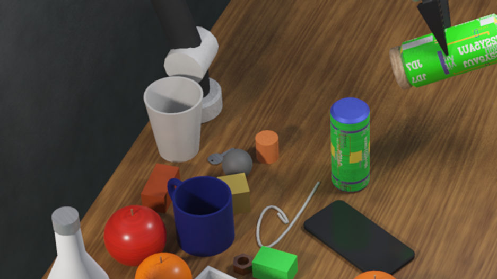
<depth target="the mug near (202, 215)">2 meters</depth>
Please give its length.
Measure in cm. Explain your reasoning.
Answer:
Distance from the camera ≈ 200.0 cm (as stated)
Opposite edges: (198, 176), (204, 256)
Apparent size = √((204 − 198)² + (256 − 176)²) = 80 px
Focal length ≈ 1720 px
True size = distance from the camera × apparent size / focal length = 200.0 × 80 / 1720 = 9.3 cm
